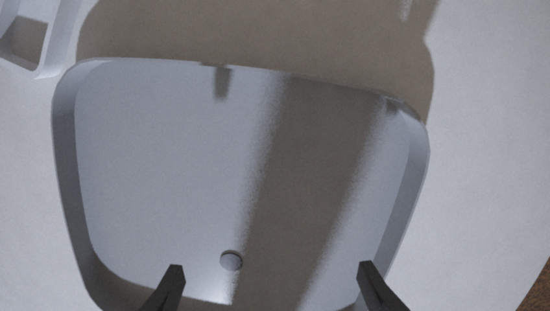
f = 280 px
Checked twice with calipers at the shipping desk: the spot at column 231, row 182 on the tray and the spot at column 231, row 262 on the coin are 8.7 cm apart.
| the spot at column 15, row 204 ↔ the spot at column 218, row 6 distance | 37.5 cm. |
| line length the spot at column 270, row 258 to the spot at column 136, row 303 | 20.1 cm. |
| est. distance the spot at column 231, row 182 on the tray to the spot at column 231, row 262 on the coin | 8.7 cm. |
